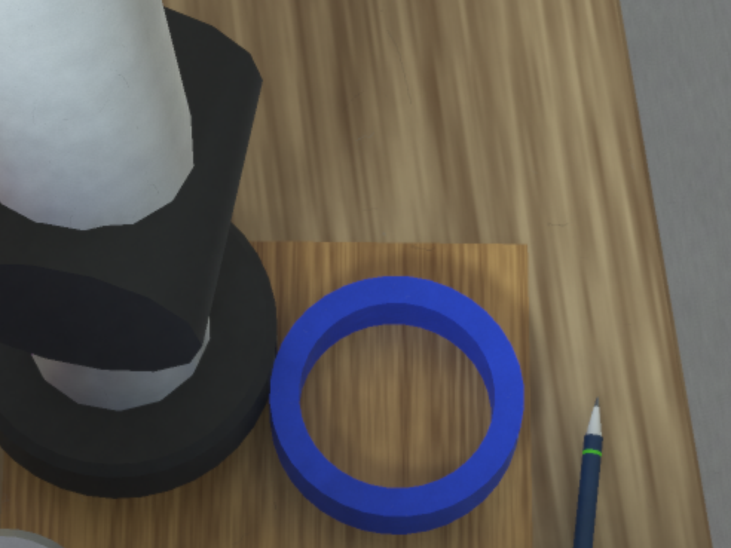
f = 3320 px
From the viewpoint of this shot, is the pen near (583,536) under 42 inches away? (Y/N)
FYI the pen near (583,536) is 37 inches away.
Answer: Y
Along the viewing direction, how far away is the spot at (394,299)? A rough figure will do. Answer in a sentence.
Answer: That's 37 inches.
